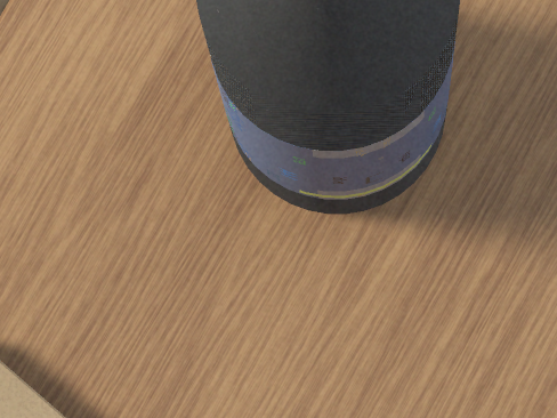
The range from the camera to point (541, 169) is 1235mm.
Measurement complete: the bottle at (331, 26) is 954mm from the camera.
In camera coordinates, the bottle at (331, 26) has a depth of 954mm.
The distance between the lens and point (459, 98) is 1220mm.
